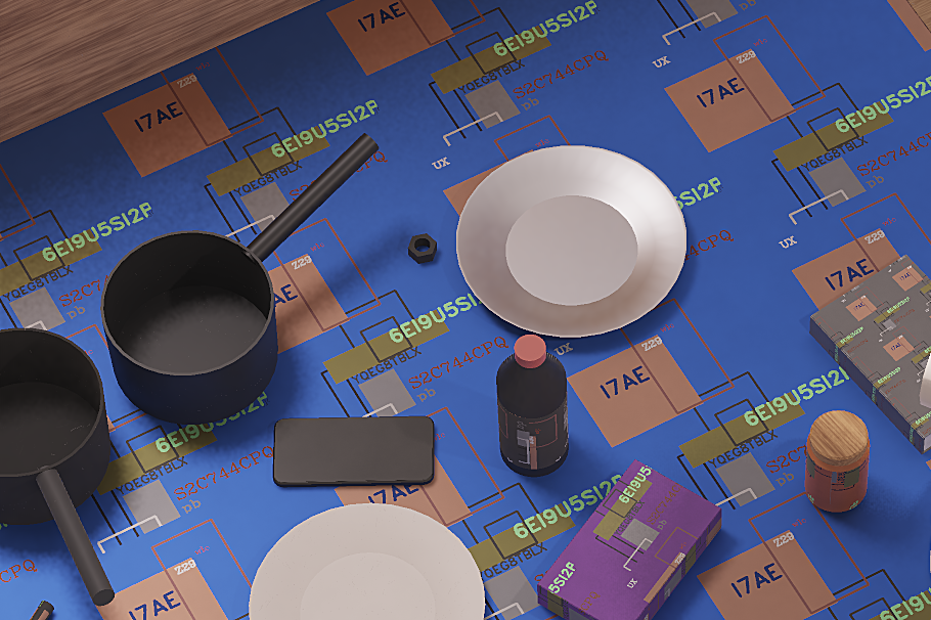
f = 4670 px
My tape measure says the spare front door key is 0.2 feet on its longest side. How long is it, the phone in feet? 0.5 feet.
